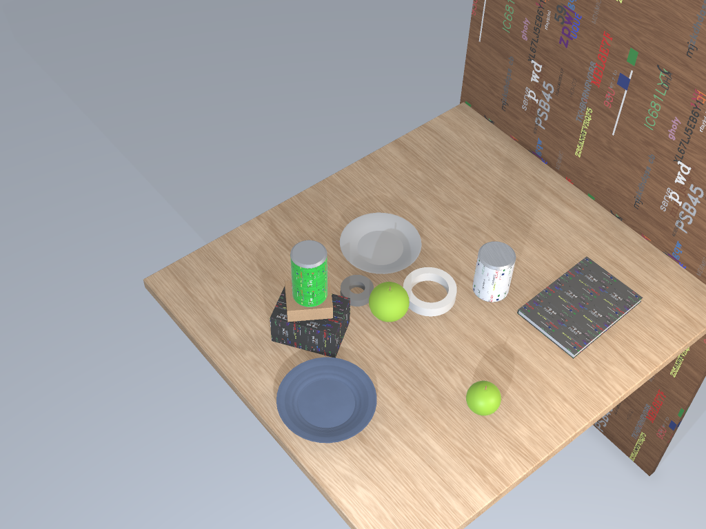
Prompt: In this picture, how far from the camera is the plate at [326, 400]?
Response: Roughly 5.9 ft

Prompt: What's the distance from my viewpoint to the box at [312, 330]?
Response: Roughly 5.9 ft

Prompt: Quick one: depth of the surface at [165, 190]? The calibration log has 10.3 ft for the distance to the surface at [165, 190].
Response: 10.3 ft

